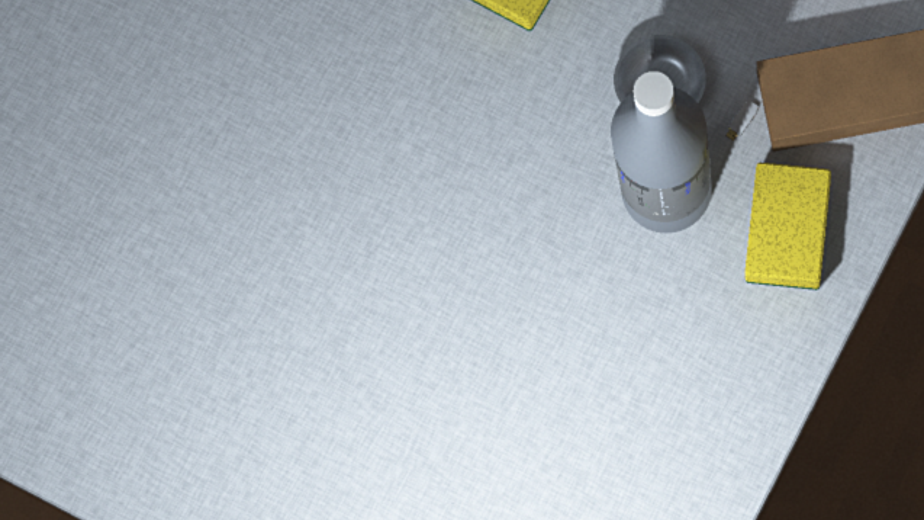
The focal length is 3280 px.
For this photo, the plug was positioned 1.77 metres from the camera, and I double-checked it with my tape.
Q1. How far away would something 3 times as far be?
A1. 5.31 metres

